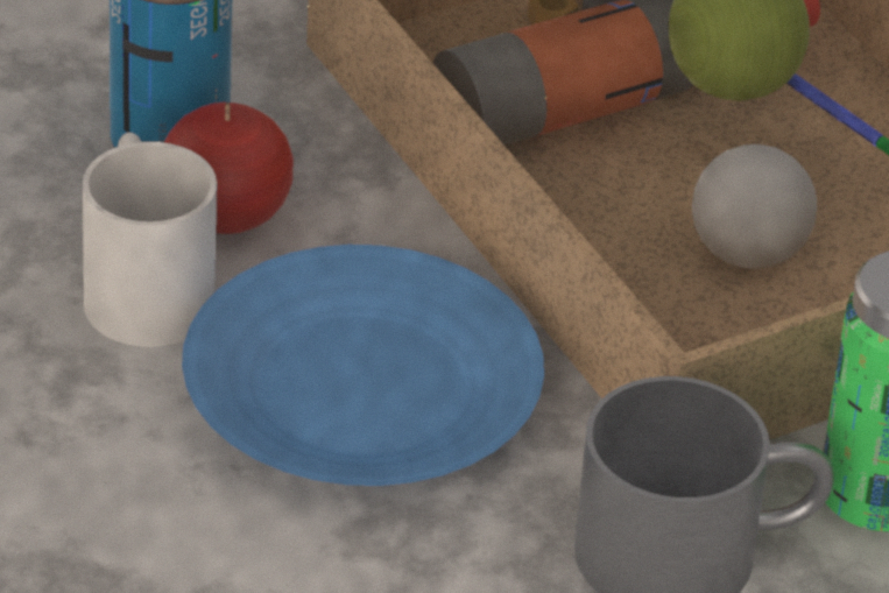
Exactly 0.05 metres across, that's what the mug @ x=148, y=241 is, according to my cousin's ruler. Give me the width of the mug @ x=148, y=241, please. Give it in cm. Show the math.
True span ~ 5.0 cm (as stated)
No estimate is needed, so the answer is 5.0 cm.
